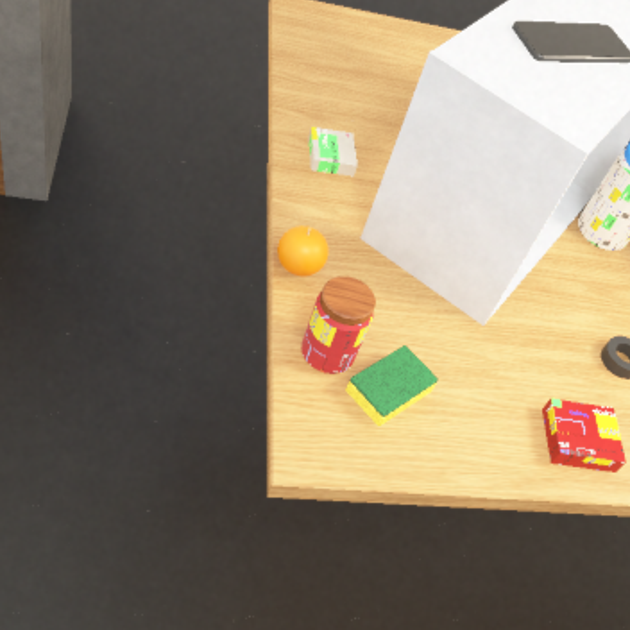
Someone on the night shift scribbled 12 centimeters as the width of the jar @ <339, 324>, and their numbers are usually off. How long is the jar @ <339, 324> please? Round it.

about 11 centimeters

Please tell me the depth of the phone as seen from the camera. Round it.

about 98 centimeters

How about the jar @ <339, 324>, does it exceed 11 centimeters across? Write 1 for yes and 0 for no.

0

